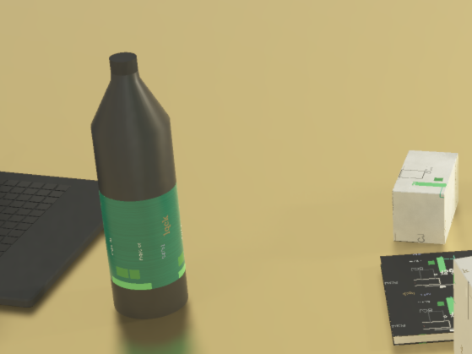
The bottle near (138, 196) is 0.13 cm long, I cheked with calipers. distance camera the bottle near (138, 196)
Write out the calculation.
0.13 cm can't be right, so I'll go by the picture.
True size: about 31.8 cm
Endpoints: (121, 52), (154, 318)
Apparent size = sqrt((154 - 121)^2 + (318 - 52)^2) = 268 px
Focal length: about 1430 px
Depth = focal length * true size / apparent size = 1430 * 31.8 / 268 = 169.7 cm
